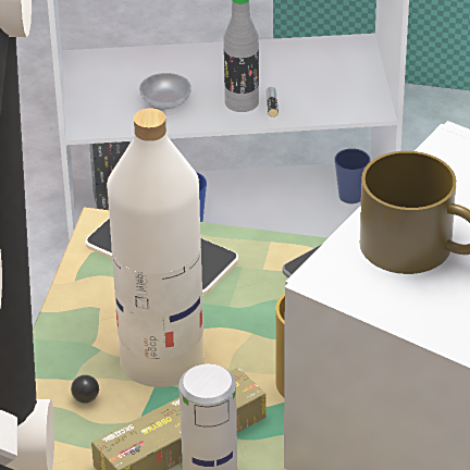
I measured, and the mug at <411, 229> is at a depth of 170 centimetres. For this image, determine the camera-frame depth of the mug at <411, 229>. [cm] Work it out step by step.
Distance from the camera = 170.0 cm (given)
There's nothing to calculate: the depth is 170.0 cm.
